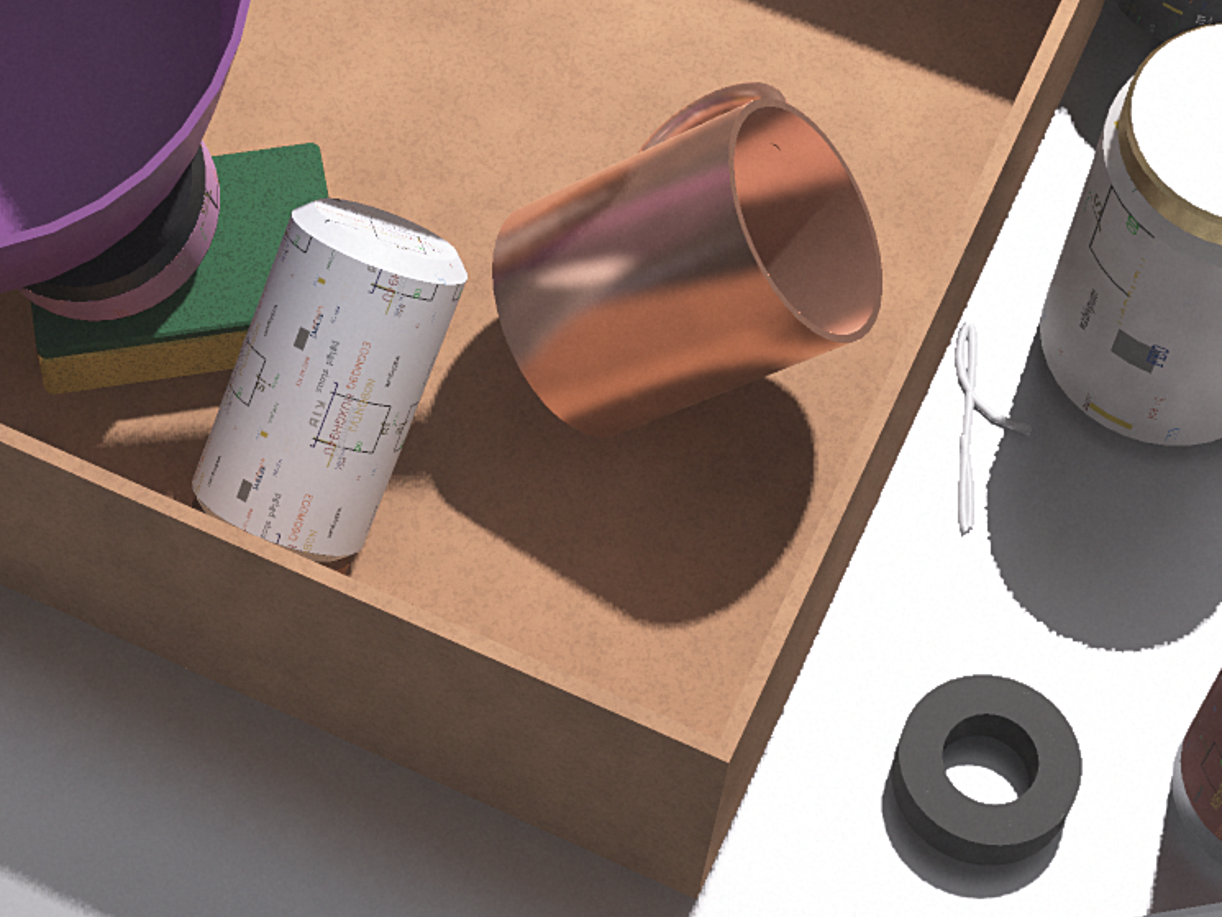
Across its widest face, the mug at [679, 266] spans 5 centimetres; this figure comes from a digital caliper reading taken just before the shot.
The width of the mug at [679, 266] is 5 centimetres.
